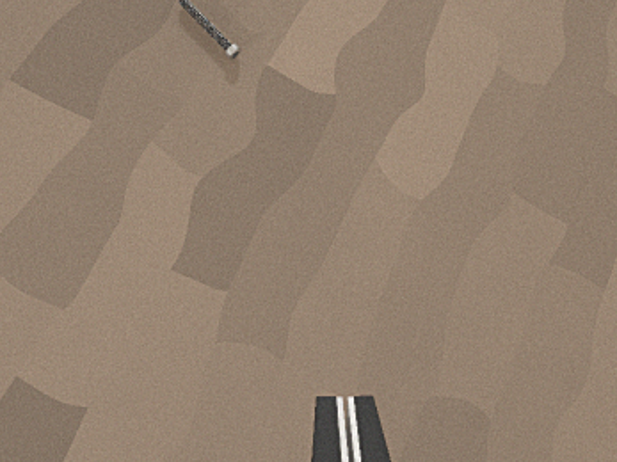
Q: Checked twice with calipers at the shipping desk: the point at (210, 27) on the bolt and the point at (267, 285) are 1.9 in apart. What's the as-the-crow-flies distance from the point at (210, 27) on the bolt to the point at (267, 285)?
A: 1.9 in.
